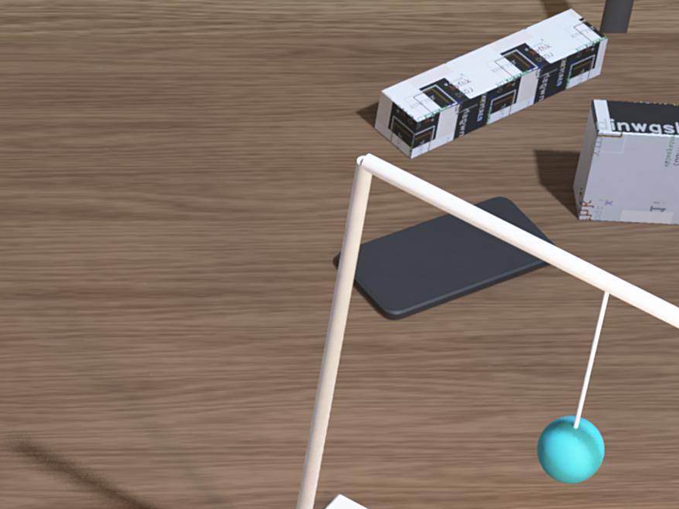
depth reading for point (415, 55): 3.08 m
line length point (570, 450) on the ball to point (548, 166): 0.6 m
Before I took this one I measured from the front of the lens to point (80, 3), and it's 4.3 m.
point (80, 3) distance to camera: 4.3 m
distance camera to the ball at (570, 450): 2.44 m
